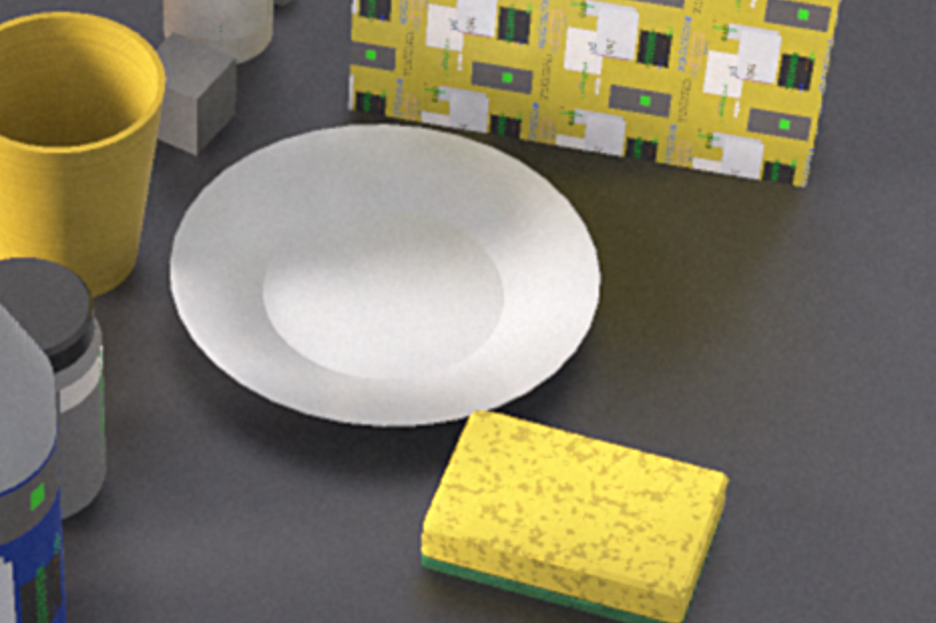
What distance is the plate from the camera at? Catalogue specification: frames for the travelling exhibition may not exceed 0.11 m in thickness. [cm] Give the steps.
Physical span ~ 18.3 cm
Edge pixels: (171, 275), (599, 275)
Span in pixels = 599 - 171 = 428 px
Focal length ~ 3430 px
Depth = focal length * physical span / span in pixels = 3430 * 18.3 / 428 = 146.7 cm
